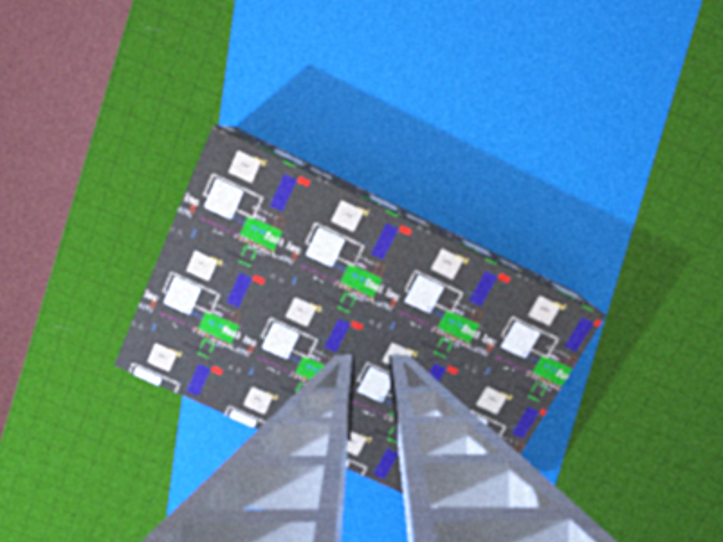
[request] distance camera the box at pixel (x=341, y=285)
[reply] About 27.3 centimeters
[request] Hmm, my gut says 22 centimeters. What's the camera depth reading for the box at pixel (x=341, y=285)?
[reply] About 27.3 centimeters
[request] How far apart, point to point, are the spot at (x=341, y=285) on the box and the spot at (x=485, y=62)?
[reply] About 14.6 centimeters
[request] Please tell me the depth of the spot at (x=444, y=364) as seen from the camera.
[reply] About 28.3 centimeters
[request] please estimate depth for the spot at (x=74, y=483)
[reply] About 35.6 centimeters
